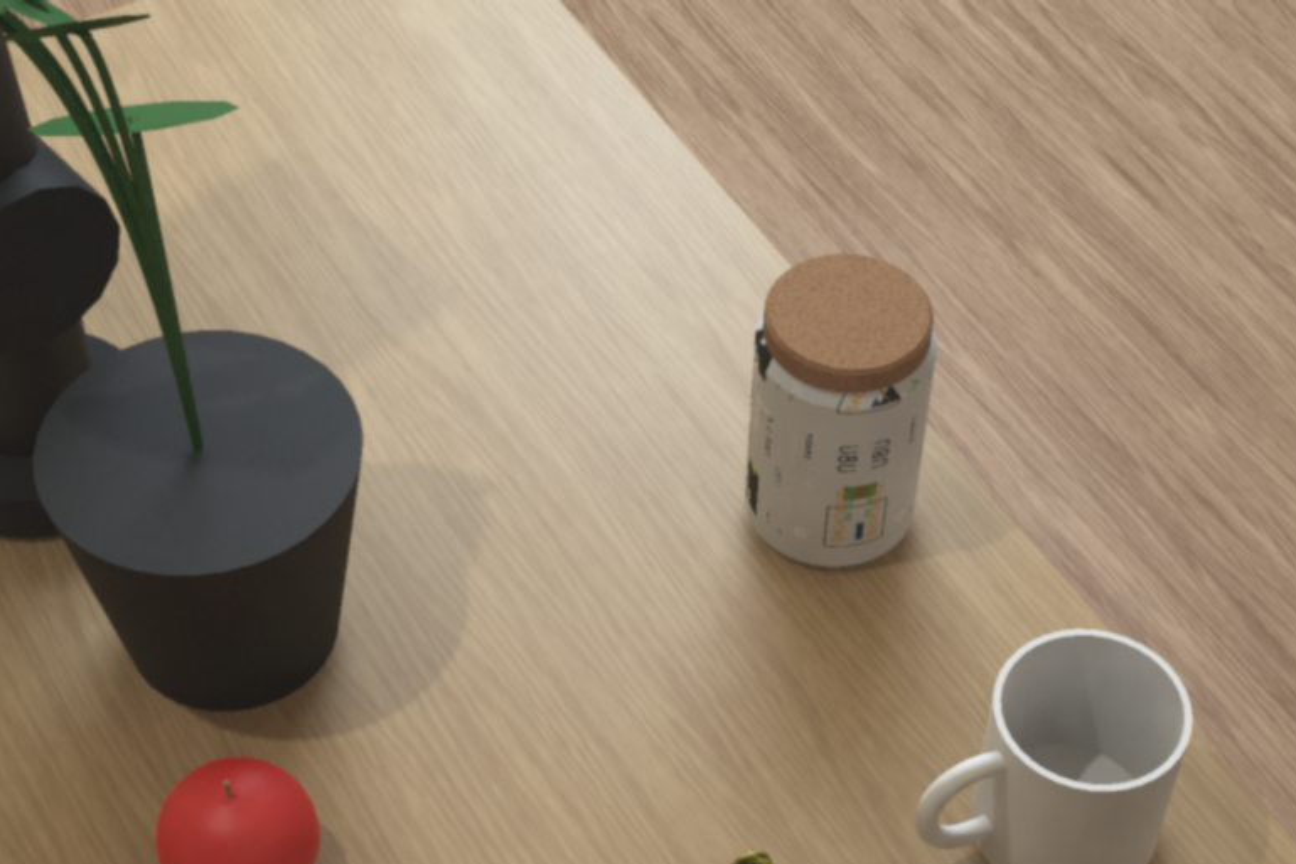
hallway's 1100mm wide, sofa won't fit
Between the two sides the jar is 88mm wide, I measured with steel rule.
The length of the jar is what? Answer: approximately 164mm
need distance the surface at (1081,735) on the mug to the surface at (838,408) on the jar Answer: approximately 202mm
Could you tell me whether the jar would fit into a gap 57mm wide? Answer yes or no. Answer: no
